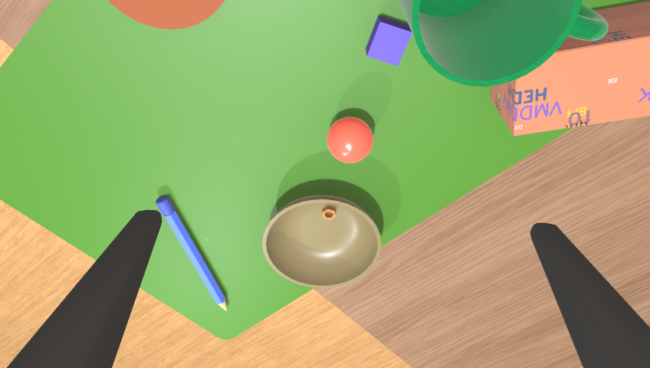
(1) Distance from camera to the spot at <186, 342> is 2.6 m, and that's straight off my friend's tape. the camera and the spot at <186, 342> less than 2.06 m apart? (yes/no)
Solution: no
